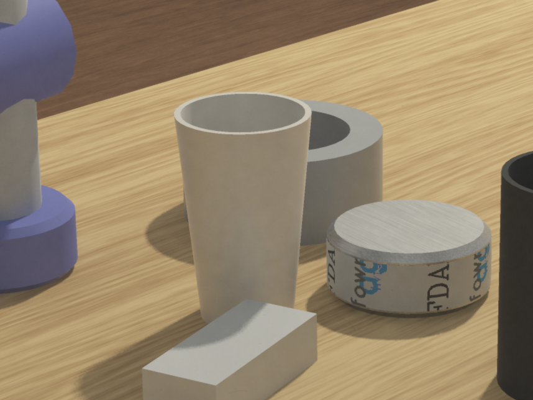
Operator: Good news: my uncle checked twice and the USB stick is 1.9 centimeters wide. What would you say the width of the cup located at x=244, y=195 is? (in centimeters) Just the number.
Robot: 5.8
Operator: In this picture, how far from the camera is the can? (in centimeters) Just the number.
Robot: 110
